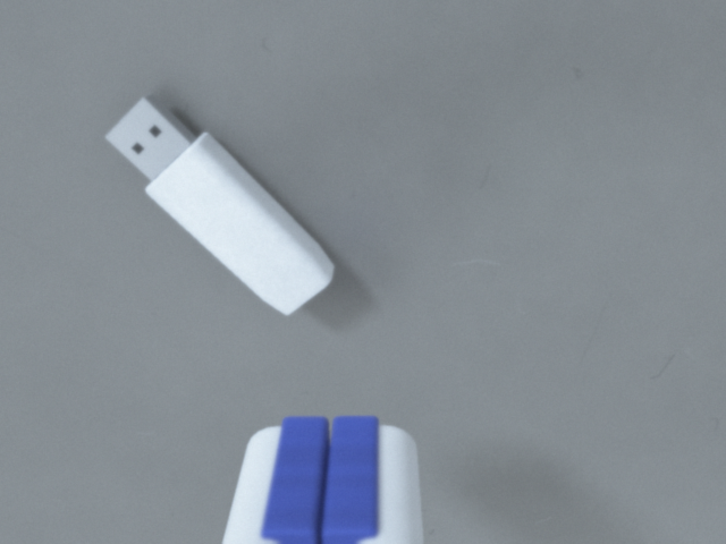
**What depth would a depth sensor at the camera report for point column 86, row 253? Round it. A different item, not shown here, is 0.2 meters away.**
0.14 meters

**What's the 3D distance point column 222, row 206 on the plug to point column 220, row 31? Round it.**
0.03 meters

